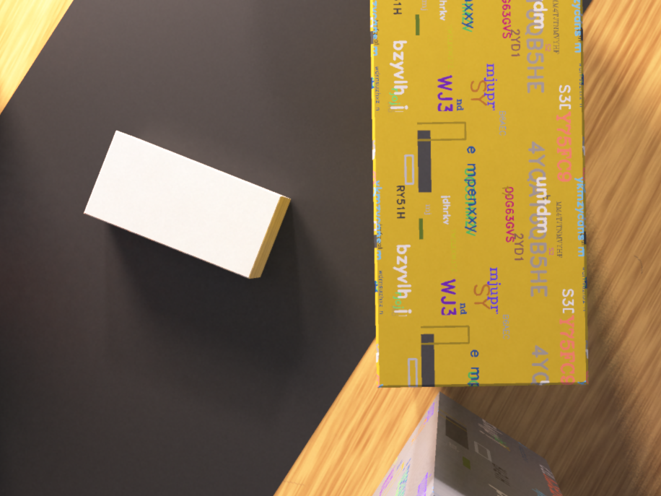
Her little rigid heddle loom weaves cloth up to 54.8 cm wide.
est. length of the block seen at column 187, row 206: 8.4 cm
